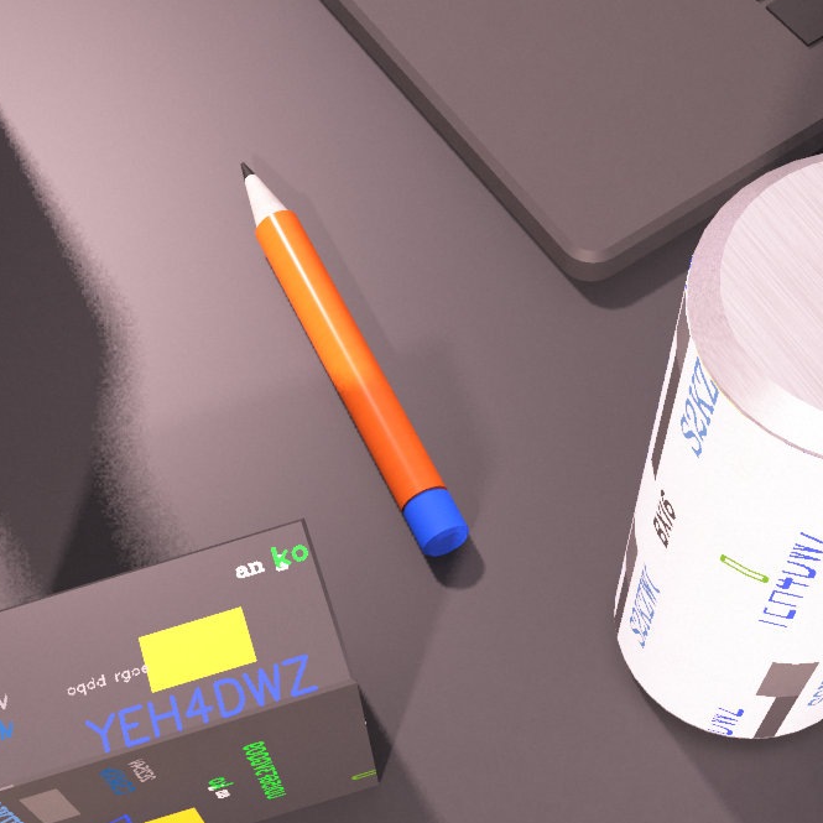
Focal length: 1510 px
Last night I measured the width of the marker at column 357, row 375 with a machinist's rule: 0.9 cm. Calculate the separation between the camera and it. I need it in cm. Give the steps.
Real size = 0.9 cm (from the question)
Endpoints: (326, 368), (367, 345)
Size in pixels = sqrt((367 - 326)^2 + (368 - 345)^2) = 47 px
Distance = focal length * real size / size in pixels = 1510 * 0.9 / 47 = 28.9 cm
